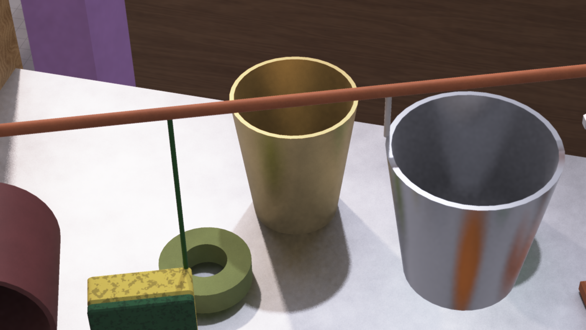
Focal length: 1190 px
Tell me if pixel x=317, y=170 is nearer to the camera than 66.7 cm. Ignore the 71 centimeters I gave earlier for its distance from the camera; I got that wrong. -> No.
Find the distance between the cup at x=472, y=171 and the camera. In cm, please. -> About 66.5 cm.
